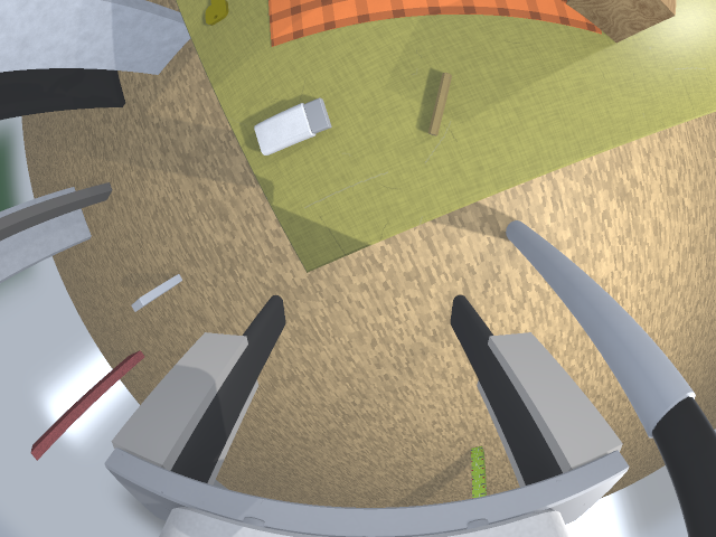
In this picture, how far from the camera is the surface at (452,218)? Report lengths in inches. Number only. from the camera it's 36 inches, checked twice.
36
